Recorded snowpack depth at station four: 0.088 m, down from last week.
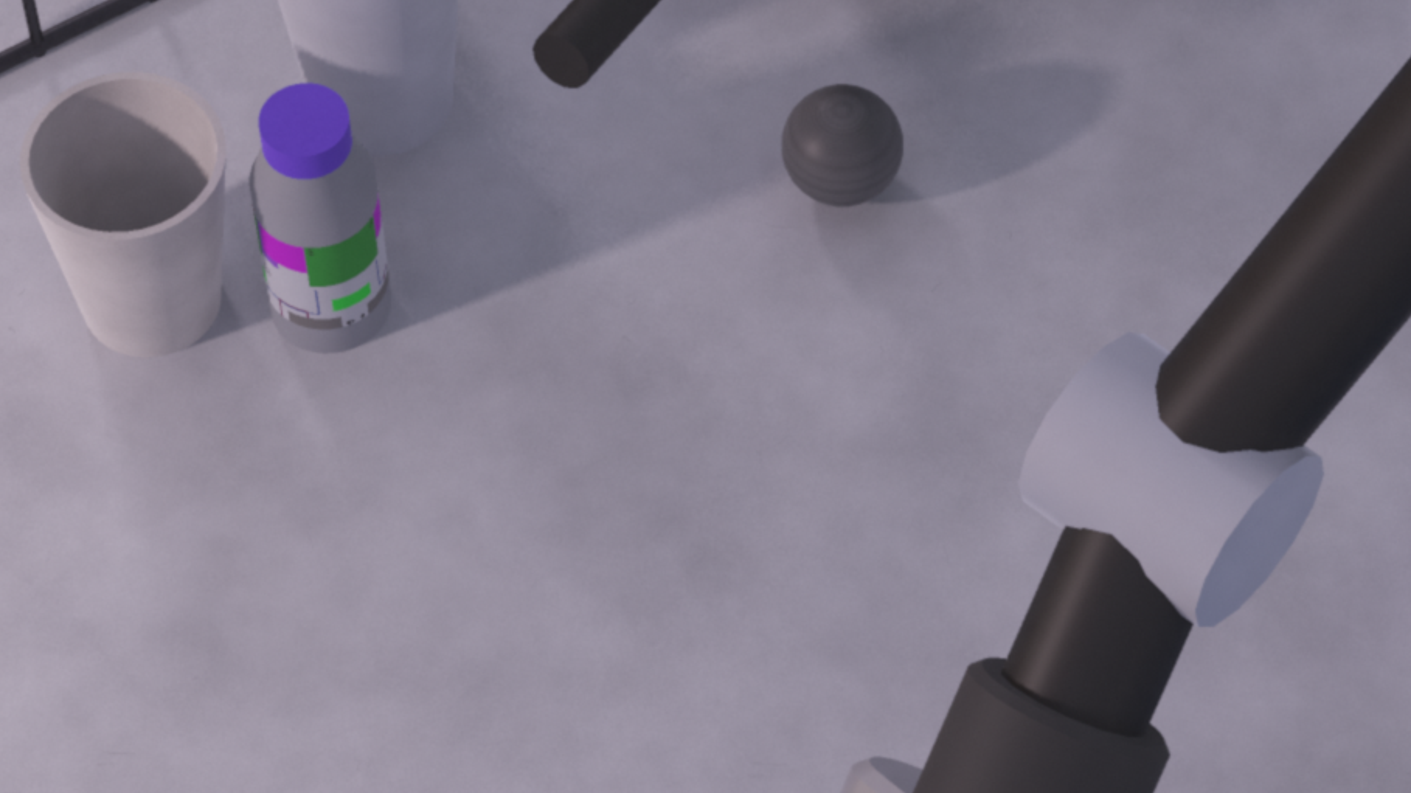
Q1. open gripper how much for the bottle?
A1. 0.04 m

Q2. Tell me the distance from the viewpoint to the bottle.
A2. 1.67 m

